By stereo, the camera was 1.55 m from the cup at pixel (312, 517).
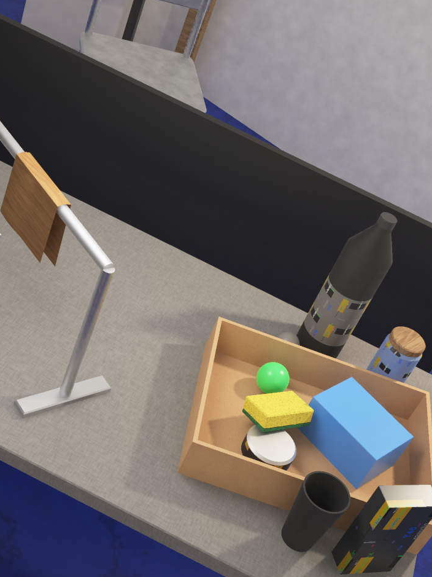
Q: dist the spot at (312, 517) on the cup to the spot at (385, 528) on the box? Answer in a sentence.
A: Taking depth into account, the spot at (312, 517) on the cup and the spot at (385, 528) on the box are 0.12 m apart.
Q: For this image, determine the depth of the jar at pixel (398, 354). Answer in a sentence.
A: The camera sees the jar at pixel (398, 354) at a depth of 1.88 m.
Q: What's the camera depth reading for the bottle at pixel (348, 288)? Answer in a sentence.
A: The bottle at pixel (348, 288) has a depth from the camera of 1.9 m.
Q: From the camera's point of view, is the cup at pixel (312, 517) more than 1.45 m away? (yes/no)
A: Yes
